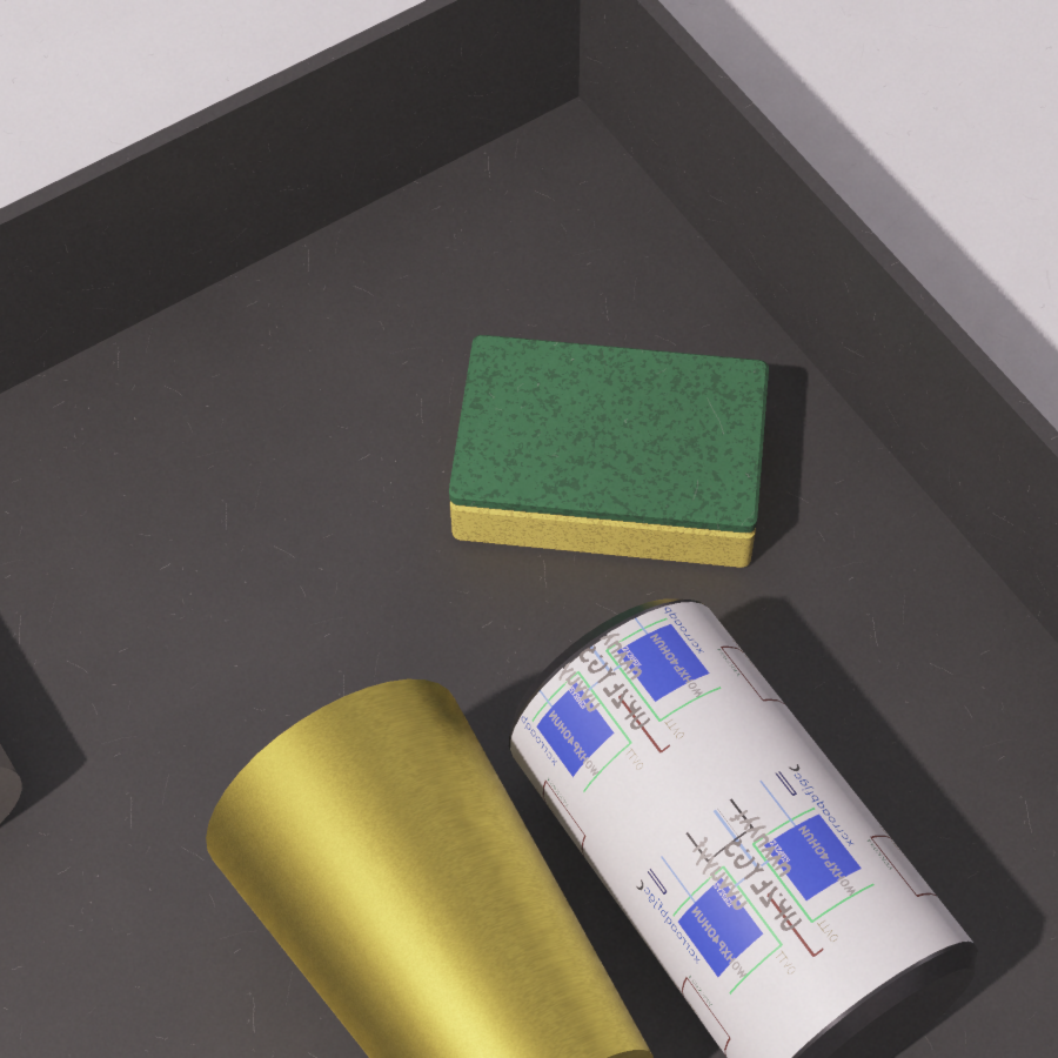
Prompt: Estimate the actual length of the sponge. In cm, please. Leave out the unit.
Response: 8.8

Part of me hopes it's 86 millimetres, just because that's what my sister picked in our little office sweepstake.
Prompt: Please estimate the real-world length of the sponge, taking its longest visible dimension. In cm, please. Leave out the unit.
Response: 8.8

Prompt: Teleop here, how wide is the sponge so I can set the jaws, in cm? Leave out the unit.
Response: 6.2

